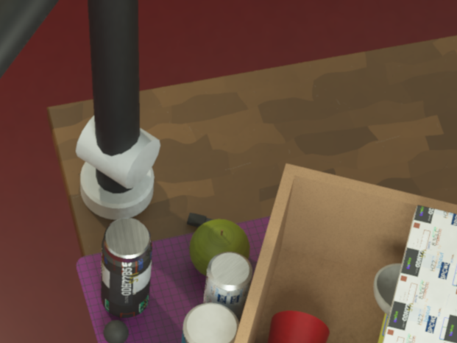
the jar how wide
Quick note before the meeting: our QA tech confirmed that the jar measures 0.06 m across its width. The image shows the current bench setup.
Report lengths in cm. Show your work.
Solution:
Physical size = 6.0 cm (as stated)
There's nothing to calculate: the width is 6.0 cm.
